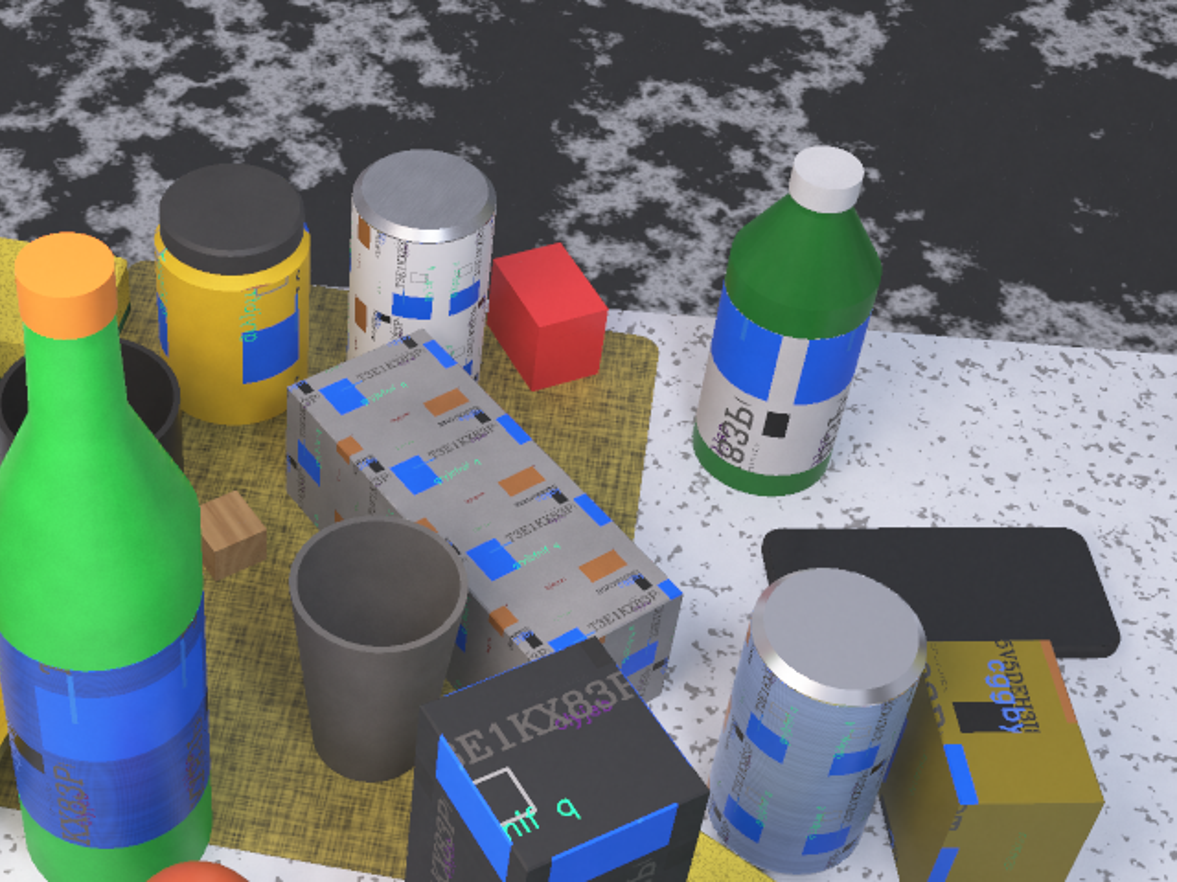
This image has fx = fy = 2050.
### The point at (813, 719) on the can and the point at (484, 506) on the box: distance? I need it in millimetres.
180

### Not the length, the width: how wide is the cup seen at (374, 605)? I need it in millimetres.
62

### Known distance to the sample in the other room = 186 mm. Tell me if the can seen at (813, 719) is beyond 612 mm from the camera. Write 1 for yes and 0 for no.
1

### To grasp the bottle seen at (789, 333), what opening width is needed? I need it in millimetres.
66

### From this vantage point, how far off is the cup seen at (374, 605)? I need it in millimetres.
852

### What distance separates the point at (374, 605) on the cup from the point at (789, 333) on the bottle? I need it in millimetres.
223

